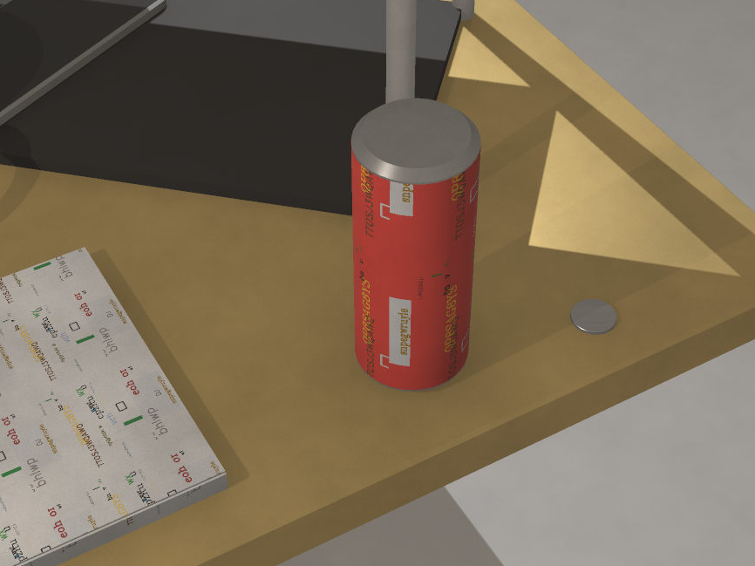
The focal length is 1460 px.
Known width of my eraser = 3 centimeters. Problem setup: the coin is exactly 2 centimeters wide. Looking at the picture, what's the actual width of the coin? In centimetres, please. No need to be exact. 2 centimeters
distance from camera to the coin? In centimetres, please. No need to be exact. about 63 centimeters
